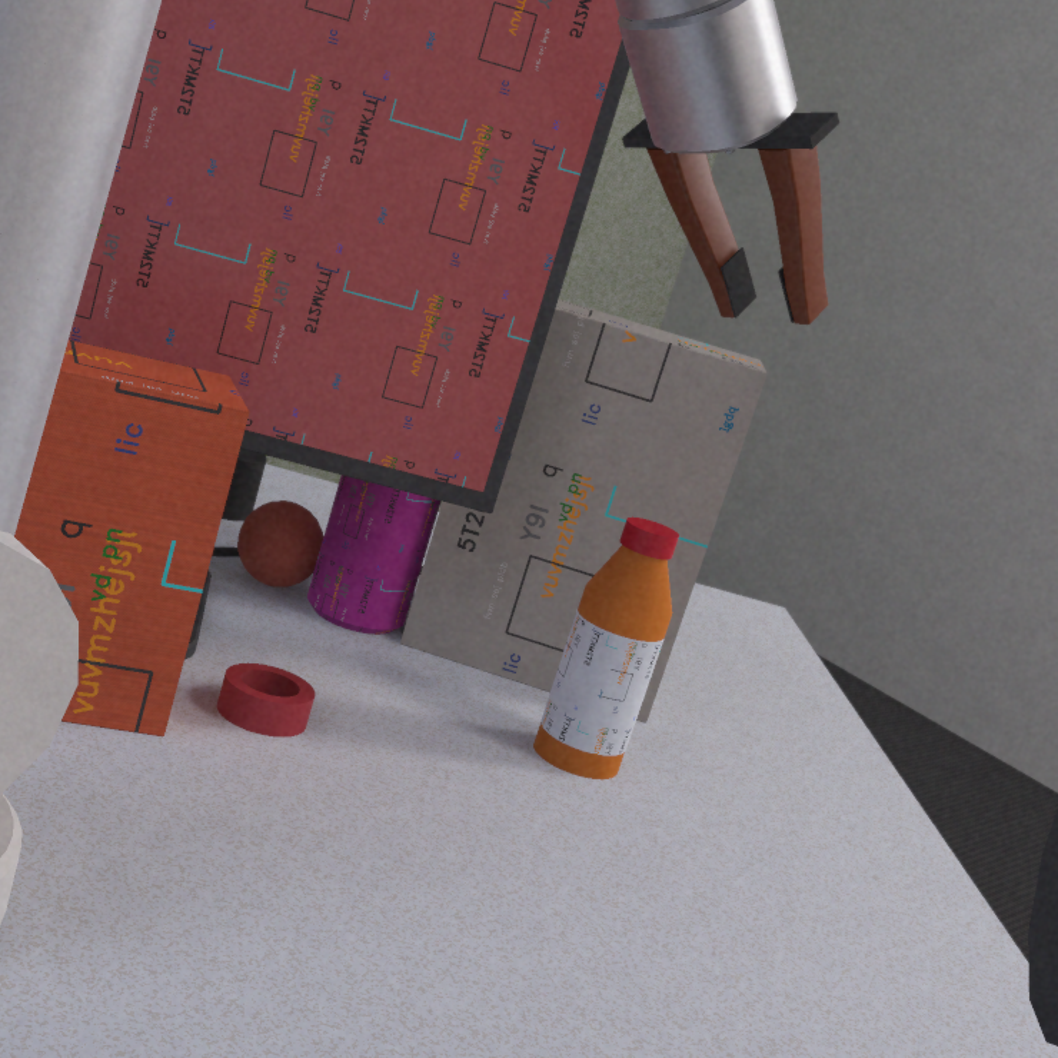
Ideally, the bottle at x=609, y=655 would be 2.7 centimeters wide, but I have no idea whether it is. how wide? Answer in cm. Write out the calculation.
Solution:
Depth ≈ 88.2 cm
Edges: (571, 633), (655, 661)
Apparent span = sqrt((655 - 571)^2 + (661 - 633)^2) = 89 px
Focal length ≈ 1600 px
Actual span = depth * apparent span / focal length = 88.2 * 89 / 1600 = 4.9 cm
